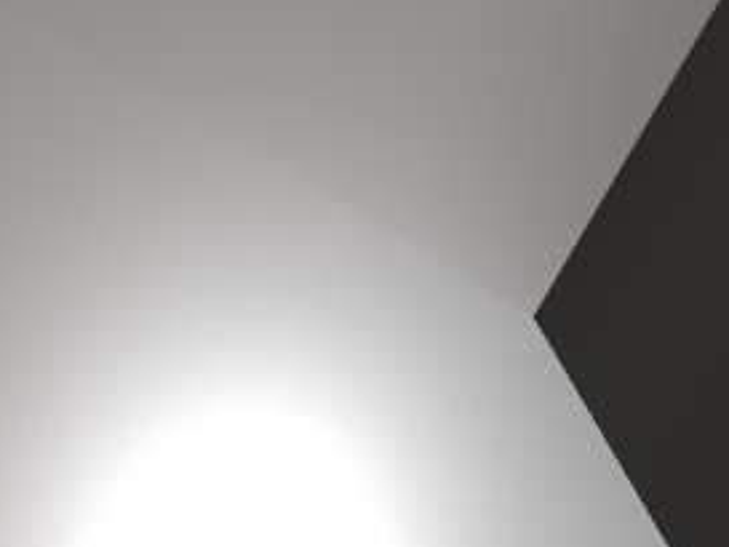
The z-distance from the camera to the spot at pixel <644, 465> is 5.7 inches.
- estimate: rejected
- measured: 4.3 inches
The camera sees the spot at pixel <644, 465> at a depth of 4.3 inches.
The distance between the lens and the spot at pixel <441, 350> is 5.9 inches.
